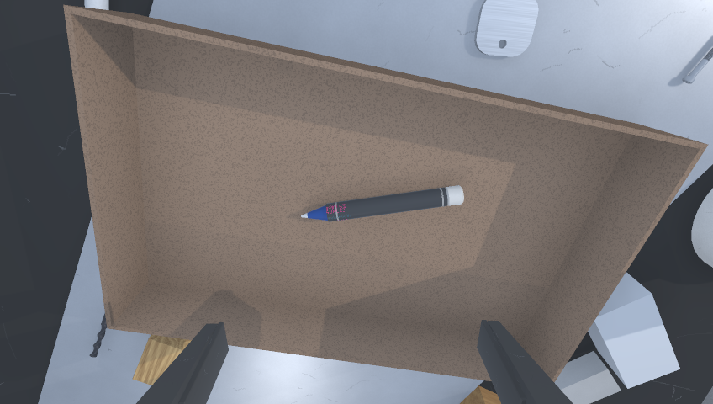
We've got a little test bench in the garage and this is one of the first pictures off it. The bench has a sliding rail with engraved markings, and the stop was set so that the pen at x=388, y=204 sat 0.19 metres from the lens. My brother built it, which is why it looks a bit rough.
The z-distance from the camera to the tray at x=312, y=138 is 0.18 metres.
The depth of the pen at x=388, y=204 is 0.19 metres.
